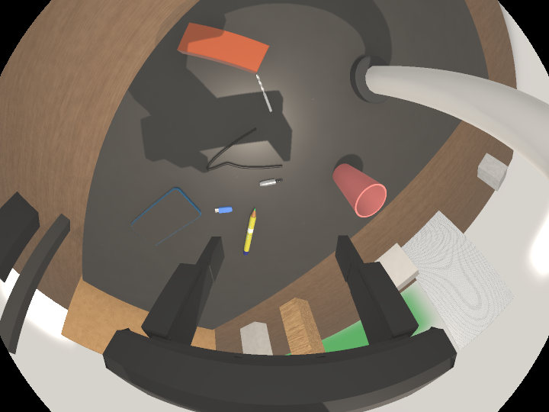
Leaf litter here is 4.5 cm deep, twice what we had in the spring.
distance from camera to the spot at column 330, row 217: 42.4 cm
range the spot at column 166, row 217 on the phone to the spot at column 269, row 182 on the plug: 21 cm
